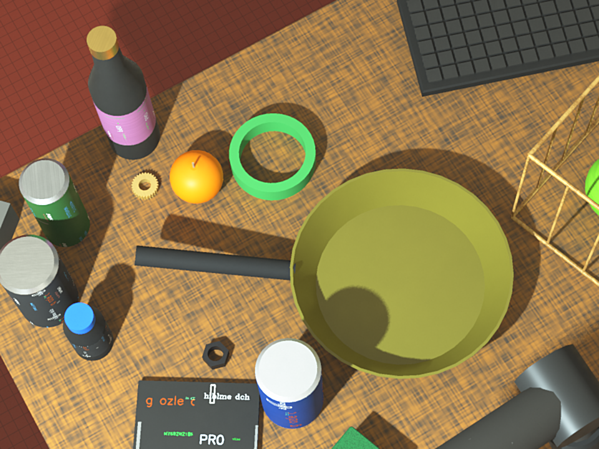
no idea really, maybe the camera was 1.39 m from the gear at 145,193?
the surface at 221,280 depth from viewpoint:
1.57 m
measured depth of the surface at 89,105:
2.6 m
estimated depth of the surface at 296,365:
1.4 m
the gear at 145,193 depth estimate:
1.6 m
